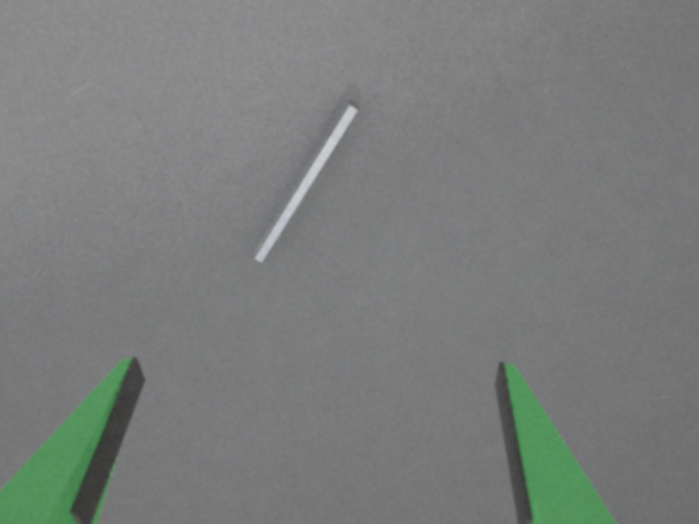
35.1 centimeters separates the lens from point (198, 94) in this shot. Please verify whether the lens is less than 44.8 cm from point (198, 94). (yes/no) yes
